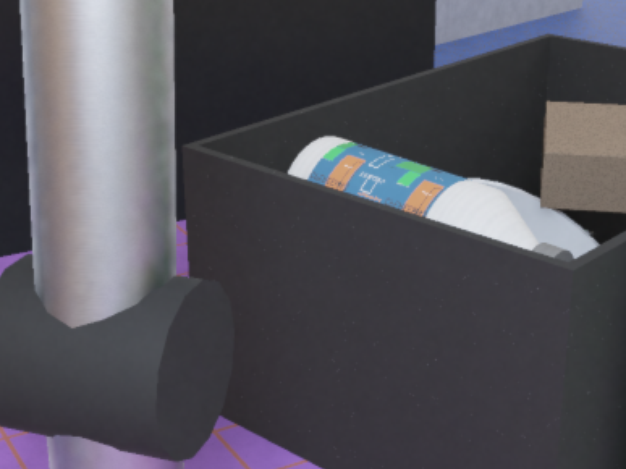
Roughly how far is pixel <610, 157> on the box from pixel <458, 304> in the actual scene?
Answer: 221 mm.
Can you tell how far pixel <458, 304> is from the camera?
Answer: 577 mm.
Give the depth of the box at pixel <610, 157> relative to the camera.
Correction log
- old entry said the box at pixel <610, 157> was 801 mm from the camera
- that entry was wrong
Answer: 747 mm.
